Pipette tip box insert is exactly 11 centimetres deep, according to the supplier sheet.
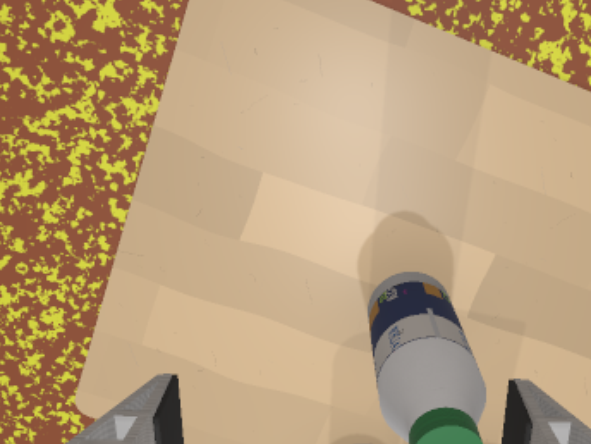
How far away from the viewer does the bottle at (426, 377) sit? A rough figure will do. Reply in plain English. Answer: It's roughly 29 centimetres from the lens.
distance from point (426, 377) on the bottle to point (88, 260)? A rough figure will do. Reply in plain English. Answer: Approximately 21 centimetres.
